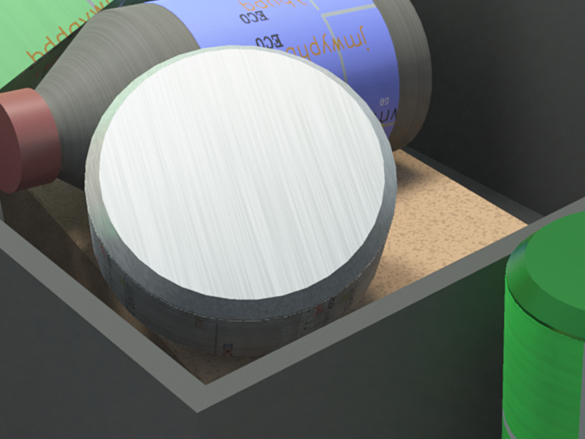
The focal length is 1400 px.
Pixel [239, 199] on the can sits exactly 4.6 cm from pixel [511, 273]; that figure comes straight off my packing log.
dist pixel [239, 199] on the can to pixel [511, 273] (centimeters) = 4.6
